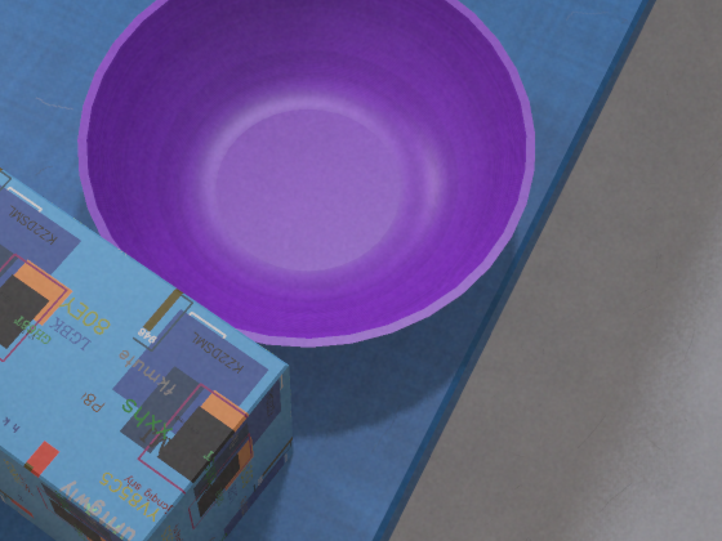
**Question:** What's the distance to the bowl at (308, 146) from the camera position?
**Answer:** Approximately 609 mm.

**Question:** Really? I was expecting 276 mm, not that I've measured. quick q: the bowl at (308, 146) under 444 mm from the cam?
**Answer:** No.

